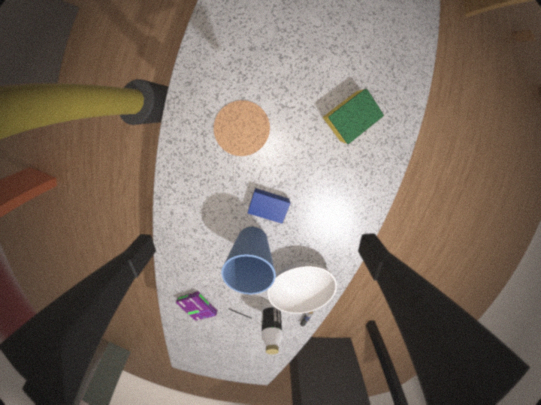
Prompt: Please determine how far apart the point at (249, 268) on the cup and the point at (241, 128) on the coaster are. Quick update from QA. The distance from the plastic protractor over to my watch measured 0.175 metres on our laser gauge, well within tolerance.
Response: They're about 0.261 metres apart.

